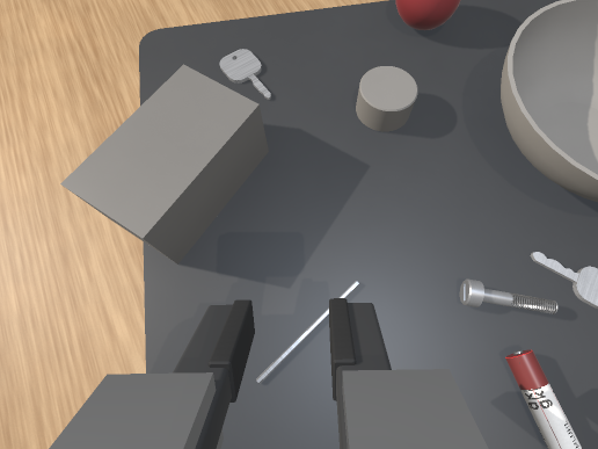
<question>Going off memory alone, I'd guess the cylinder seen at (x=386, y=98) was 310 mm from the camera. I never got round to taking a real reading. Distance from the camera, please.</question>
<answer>Approx. 226 mm</answer>
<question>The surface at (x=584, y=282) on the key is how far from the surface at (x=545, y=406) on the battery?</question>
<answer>Approx. 81 mm</answer>
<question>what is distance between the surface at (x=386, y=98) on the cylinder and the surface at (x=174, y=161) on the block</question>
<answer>Approx. 141 mm</answer>
